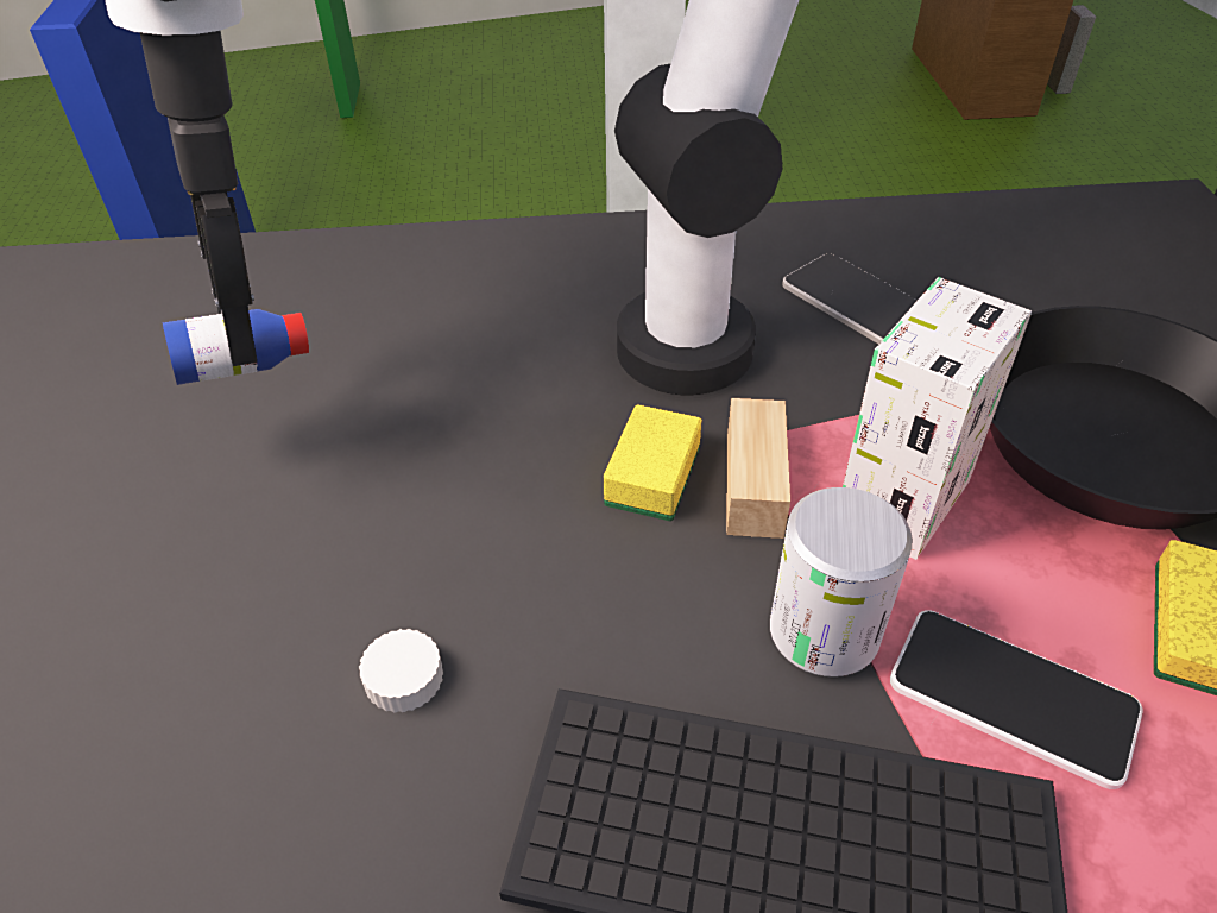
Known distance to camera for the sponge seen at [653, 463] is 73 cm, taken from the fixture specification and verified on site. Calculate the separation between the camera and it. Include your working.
Depth = 73.0 cm (as stated)
Answer: 73.0 cm
